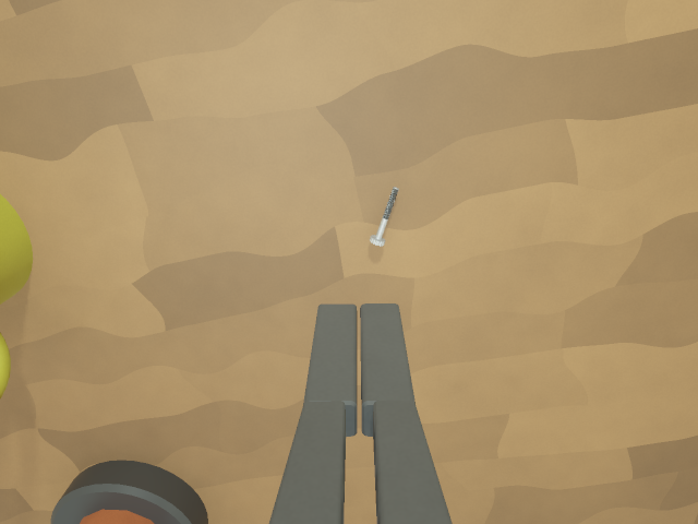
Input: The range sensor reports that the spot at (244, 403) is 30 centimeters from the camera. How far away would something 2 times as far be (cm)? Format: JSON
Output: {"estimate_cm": 60}
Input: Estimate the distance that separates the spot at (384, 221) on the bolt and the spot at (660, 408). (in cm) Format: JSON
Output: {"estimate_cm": 21.1}
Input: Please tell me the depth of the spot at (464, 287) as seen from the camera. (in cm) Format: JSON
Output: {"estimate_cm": 26.1}
